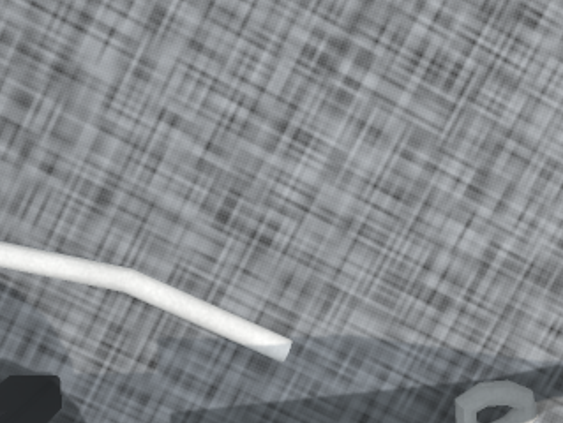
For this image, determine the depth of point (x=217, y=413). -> Roughly 13.1 cm.
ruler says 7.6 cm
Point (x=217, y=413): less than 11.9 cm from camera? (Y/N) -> Y.
